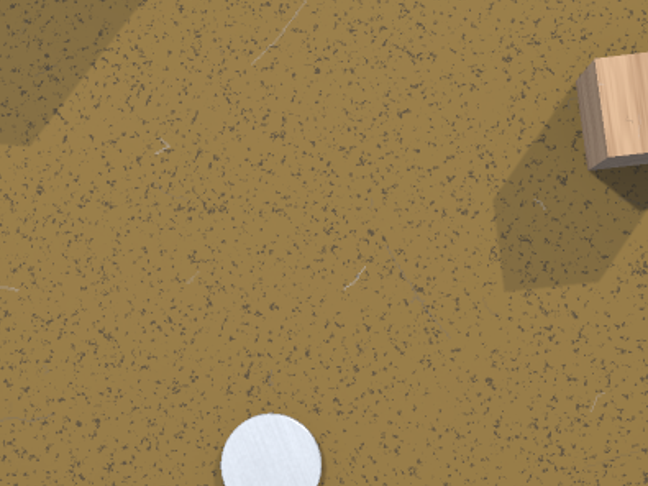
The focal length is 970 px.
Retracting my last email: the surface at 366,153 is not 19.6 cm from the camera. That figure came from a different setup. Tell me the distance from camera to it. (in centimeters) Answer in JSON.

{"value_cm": 20}

